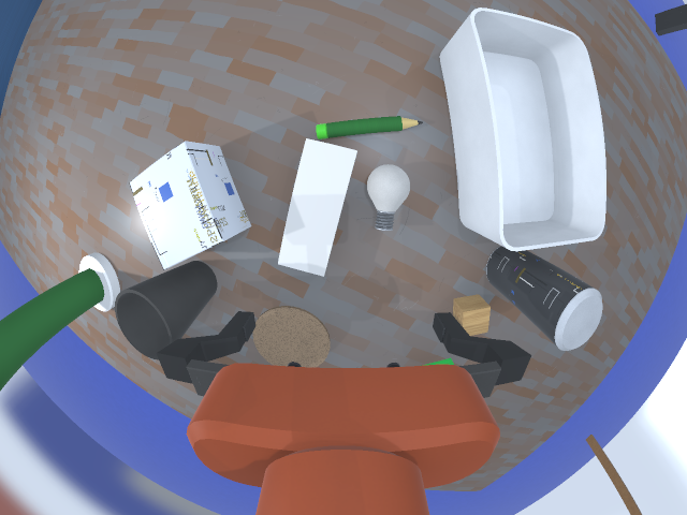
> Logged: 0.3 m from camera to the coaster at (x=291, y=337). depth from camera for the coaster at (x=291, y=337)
0.3 m
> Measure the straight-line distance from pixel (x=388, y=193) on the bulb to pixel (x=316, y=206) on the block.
0.063 m
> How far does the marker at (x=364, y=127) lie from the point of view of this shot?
0.221 m
